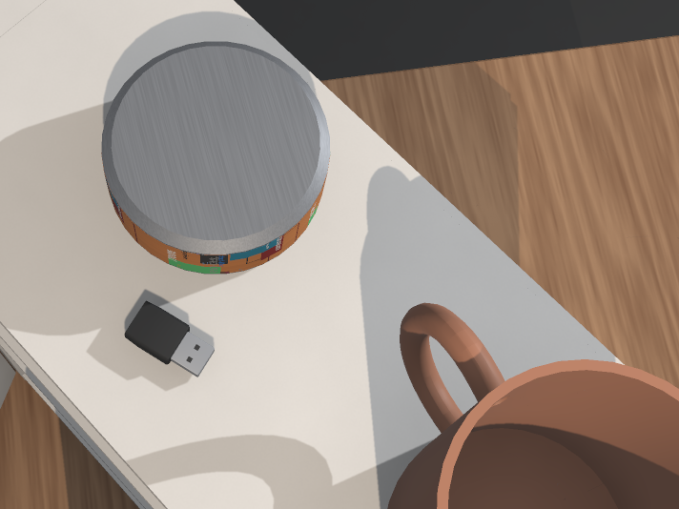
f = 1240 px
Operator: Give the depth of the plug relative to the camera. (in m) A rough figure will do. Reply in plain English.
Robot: Measured from the camera, the plug is 0.46 m away.
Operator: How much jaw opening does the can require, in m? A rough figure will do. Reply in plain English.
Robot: The can has a width of 0.08 m.
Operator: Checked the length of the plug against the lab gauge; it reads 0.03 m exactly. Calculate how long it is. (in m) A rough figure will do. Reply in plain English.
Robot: Along its longest axis, the plug measures 0.03 m.
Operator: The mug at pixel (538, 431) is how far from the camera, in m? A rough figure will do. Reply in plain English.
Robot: The depth of the mug at pixel (538, 431) is 0.42 m.
